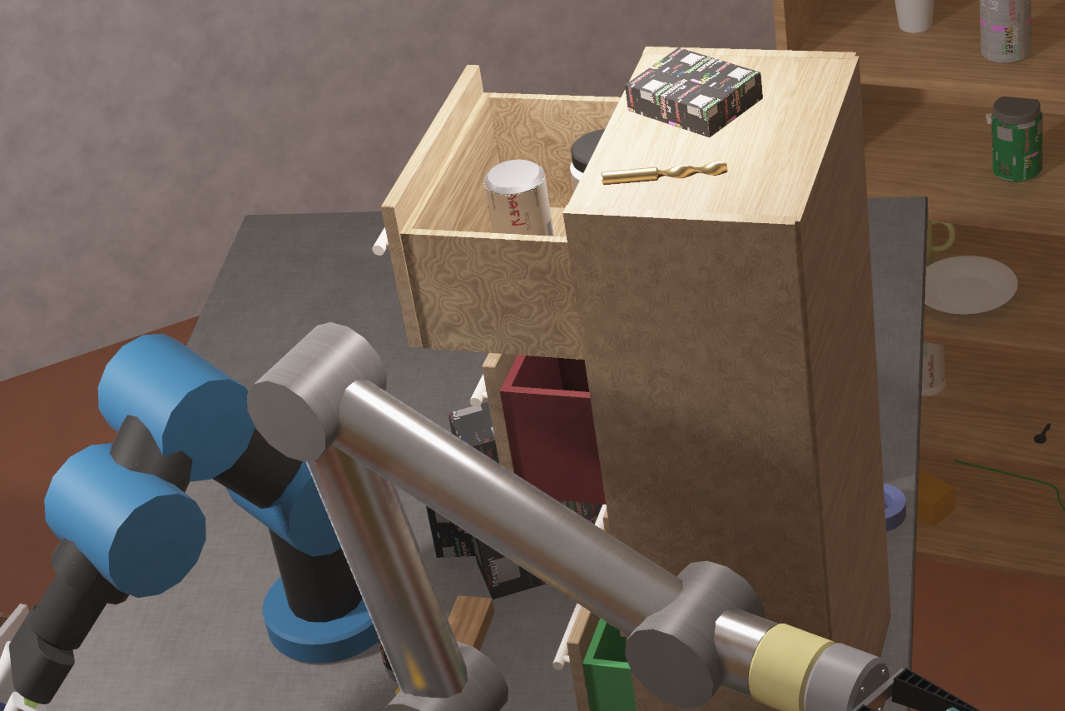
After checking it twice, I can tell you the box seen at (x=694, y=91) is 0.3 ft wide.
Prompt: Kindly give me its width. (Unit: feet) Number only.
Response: 0.3

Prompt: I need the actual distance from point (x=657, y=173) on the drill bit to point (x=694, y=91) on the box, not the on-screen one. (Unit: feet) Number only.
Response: 0.3

